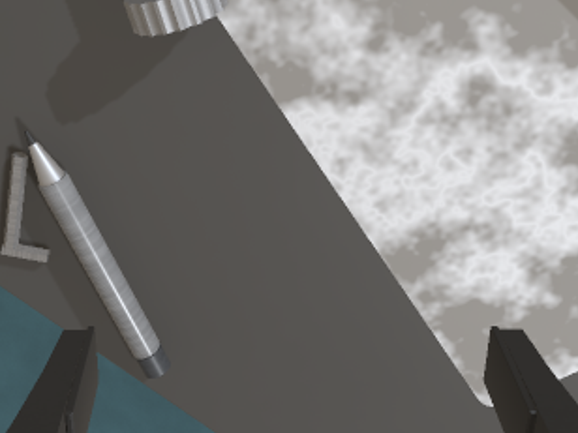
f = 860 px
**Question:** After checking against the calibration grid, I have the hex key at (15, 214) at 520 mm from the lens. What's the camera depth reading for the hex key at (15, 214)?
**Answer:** 520 mm

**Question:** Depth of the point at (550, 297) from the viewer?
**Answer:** 566 mm

